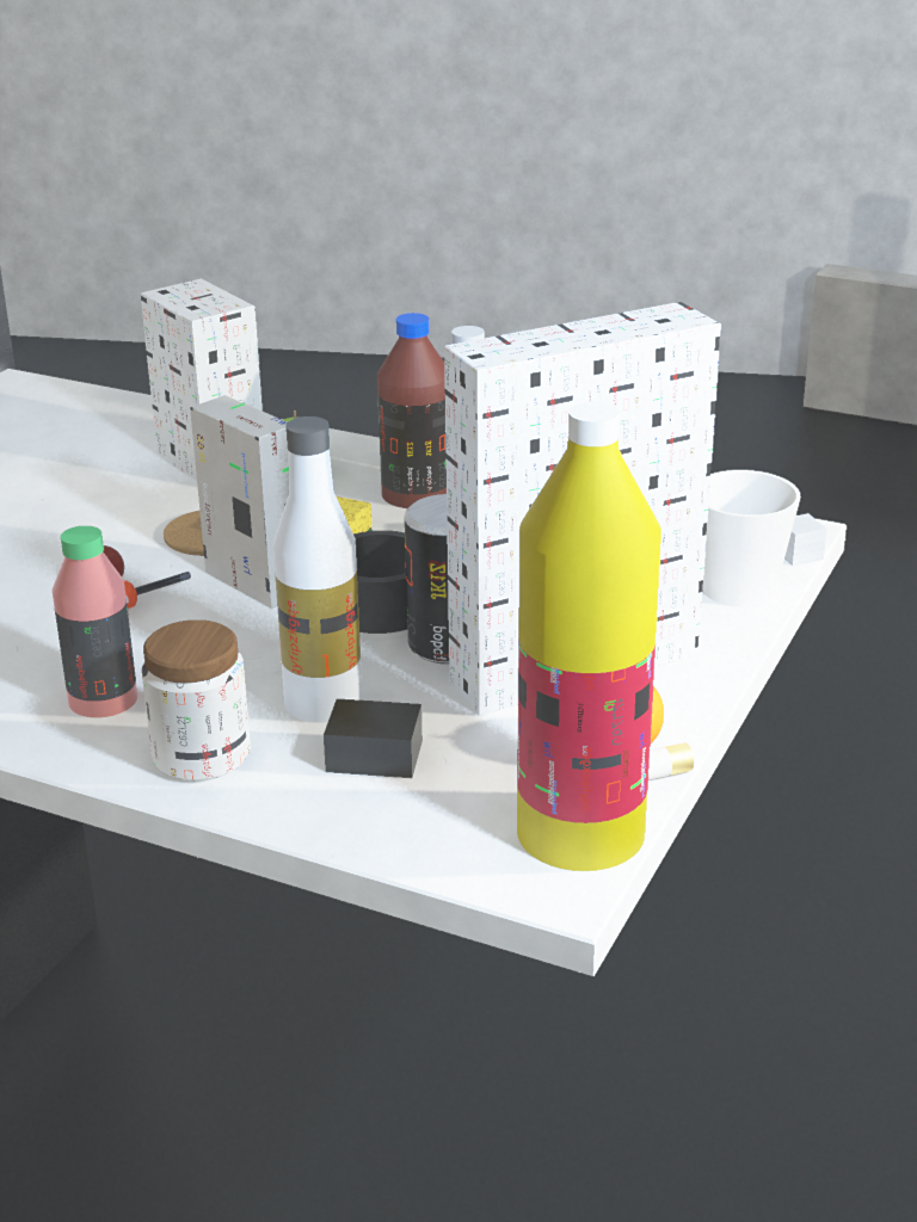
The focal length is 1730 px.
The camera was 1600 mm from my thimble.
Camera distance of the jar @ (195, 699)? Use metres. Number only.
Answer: 1.198
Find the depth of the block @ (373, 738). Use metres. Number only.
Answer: 1.226
